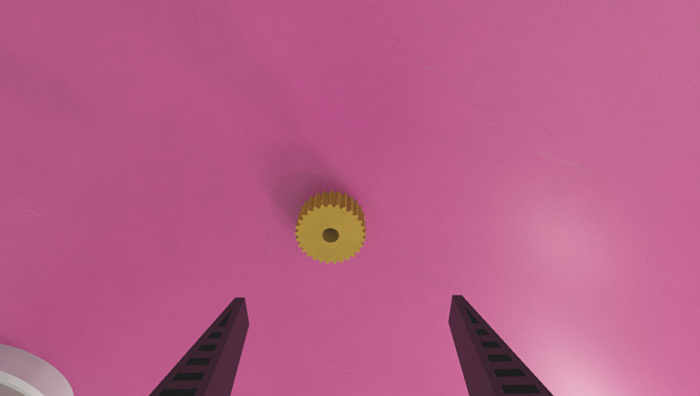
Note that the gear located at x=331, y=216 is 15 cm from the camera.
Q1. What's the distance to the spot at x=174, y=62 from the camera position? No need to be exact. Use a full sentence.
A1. Seen from the camera, the spot at x=174, y=62 lies at a depth of 14 cm.

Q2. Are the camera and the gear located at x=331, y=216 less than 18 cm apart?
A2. Yes

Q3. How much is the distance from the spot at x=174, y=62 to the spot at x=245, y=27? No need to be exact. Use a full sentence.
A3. Measured point to point, the spot at x=174, y=62 and the spot at x=245, y=27 are 3 cm apart.

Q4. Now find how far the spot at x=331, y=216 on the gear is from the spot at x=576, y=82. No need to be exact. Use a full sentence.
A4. The segment joining the spot at x=331, y=216 on the gear and the spot at x=576, y=82 has a length of 10 cm.

